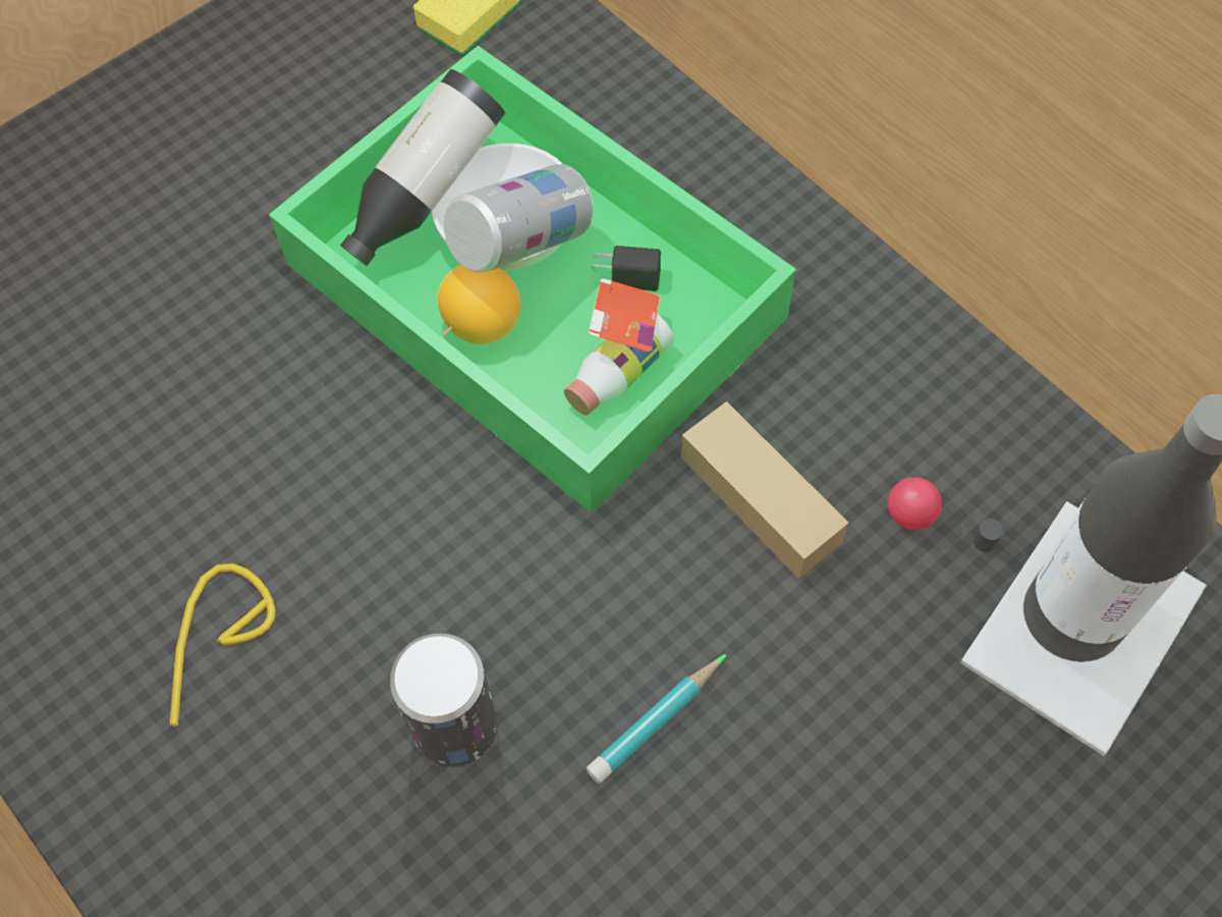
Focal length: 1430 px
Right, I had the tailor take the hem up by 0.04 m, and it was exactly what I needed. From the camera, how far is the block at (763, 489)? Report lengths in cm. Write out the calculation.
Real size ~ 5.8 cm
Edge pixels: (737, 514), (788, 463)
Size in the image = sqrt((788 - 737)**2 + (514 - 463)**2) = 72 px
Distance = focal length * real size / size in the image = 1430 * 5.8 / 72 = 115.2 cm
